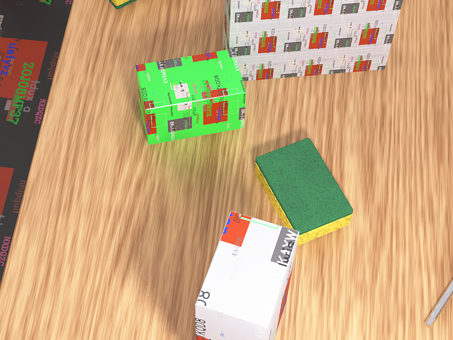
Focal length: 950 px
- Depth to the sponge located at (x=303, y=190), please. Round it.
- about 105 cm
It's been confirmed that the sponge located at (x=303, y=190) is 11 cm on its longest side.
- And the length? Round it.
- 11 cm
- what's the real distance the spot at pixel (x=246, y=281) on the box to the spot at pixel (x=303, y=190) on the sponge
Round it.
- about 24 cm
